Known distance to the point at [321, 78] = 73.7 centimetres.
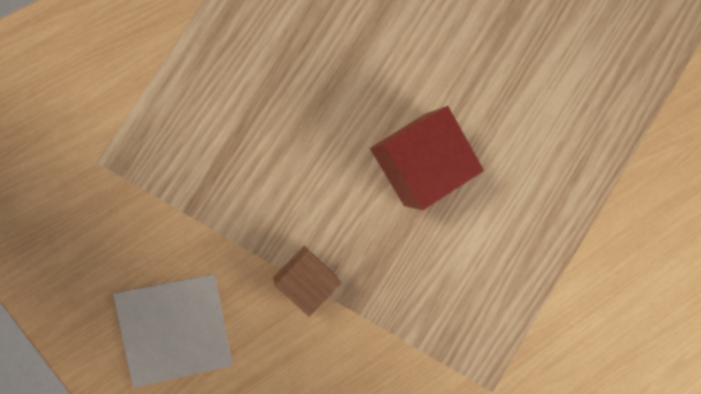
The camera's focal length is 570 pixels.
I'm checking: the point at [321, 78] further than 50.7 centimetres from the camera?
Yes.
